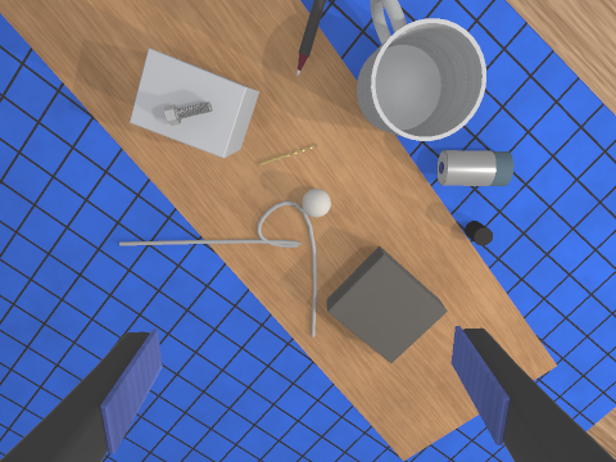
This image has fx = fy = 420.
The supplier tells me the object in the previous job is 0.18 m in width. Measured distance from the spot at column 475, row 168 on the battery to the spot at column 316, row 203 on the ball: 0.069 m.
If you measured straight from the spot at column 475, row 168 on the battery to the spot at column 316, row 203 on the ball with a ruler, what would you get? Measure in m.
0.069 m

